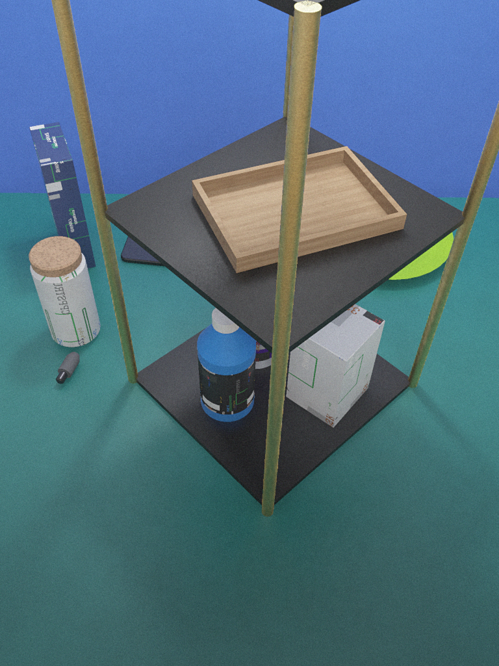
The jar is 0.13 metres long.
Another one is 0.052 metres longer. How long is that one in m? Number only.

0.182

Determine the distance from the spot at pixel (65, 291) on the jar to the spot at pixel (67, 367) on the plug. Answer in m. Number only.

0.089

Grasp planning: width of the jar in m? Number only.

0.056

